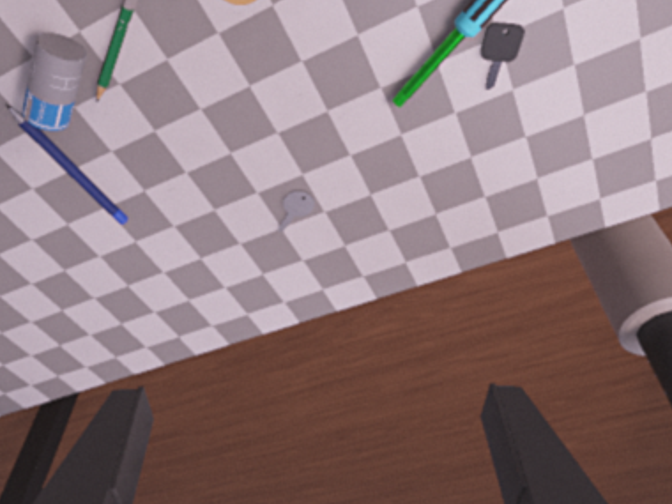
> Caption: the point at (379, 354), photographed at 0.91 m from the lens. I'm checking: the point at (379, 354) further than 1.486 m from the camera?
no
